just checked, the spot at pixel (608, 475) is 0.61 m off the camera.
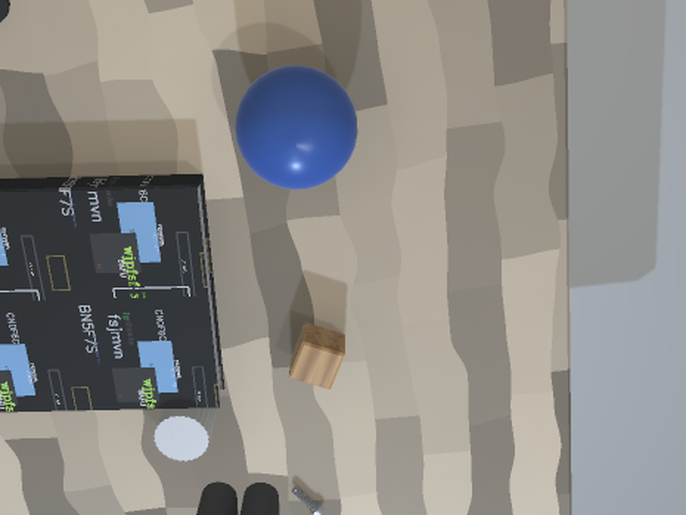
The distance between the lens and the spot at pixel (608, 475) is 0.61 m.
